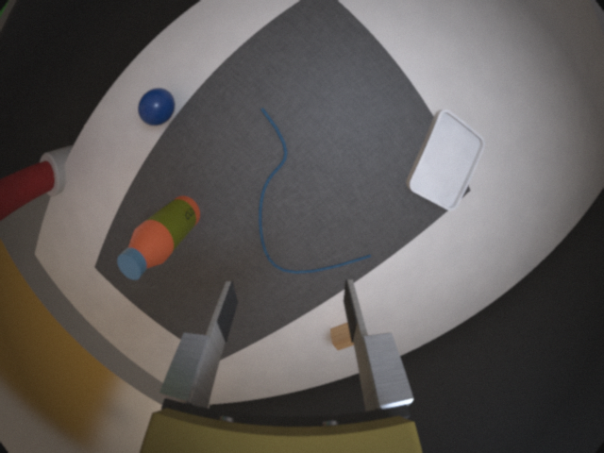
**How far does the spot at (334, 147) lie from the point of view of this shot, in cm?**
27.3 centimeters

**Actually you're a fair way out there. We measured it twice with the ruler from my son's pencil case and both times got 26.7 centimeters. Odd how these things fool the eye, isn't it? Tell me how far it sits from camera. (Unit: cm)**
26.7 centimeters

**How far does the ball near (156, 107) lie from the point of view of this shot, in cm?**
19.7 centimeters

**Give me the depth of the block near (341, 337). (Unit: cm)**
37.5 centimeters

